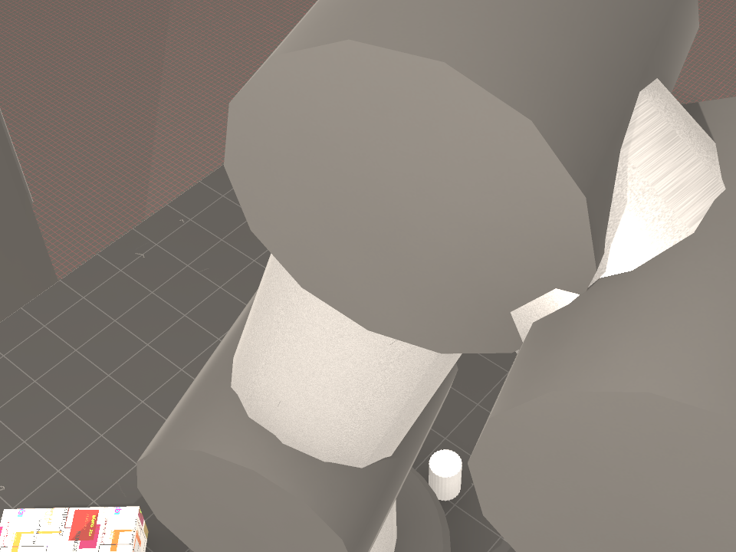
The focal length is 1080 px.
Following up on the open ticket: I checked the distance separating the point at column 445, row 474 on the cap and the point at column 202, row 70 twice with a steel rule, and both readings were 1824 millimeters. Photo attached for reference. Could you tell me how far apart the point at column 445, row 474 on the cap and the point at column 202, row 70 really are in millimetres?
1824
